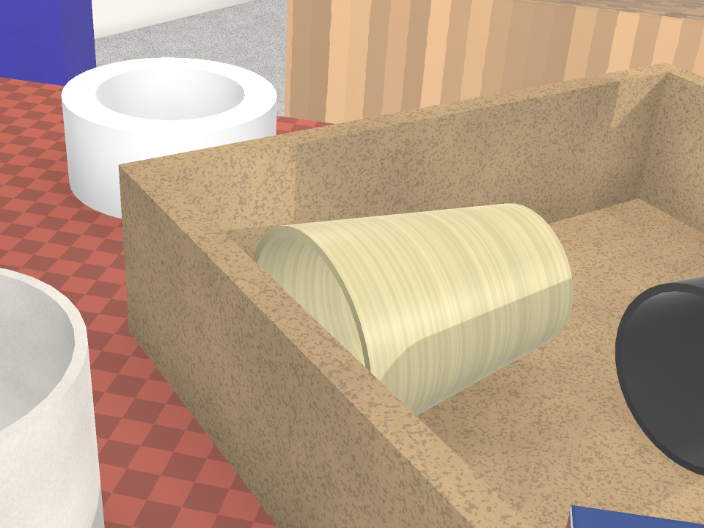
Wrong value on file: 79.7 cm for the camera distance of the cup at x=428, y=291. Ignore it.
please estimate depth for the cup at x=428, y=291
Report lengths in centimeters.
31.2 cm
